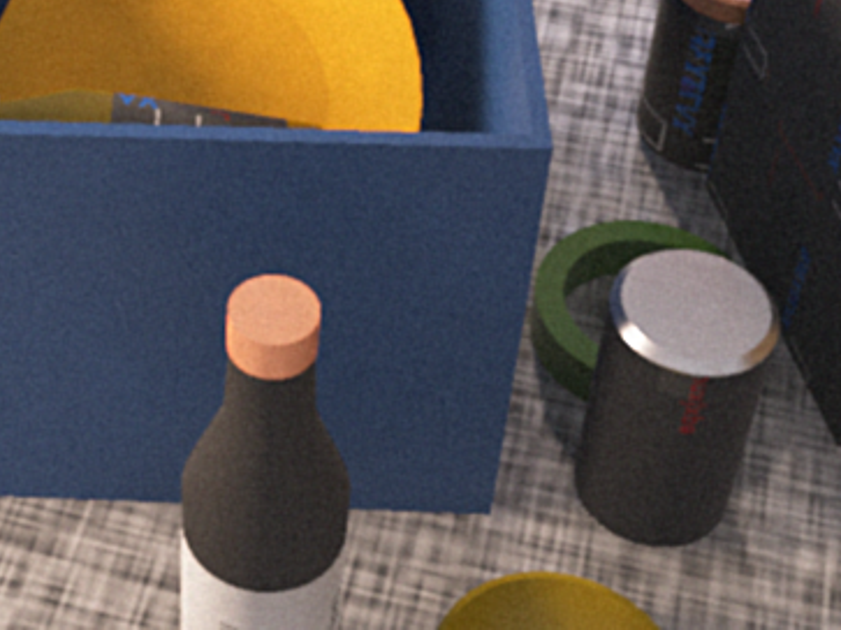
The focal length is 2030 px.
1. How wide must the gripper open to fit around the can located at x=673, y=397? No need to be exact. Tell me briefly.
That'd be about 6 centimeters.
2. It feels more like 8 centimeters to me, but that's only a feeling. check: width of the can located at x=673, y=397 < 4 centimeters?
nope
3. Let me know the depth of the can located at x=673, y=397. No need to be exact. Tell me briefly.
Depth: 79 centimeters.
